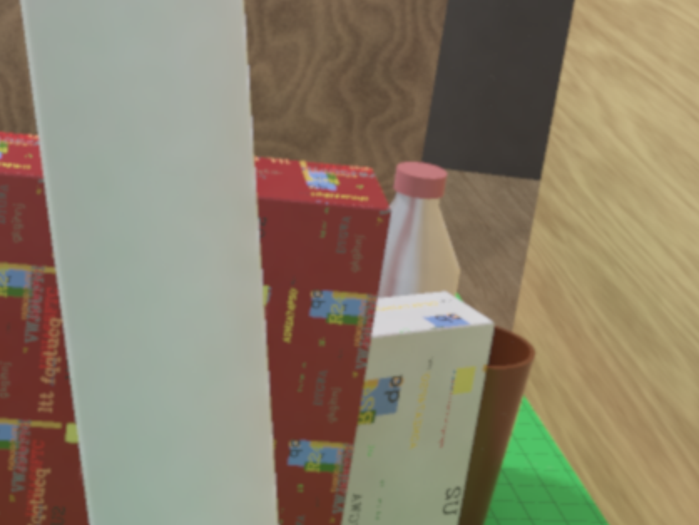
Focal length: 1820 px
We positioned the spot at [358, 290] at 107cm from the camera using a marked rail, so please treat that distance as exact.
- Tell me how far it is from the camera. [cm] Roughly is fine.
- 107cm
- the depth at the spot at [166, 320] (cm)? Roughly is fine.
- ~66cm
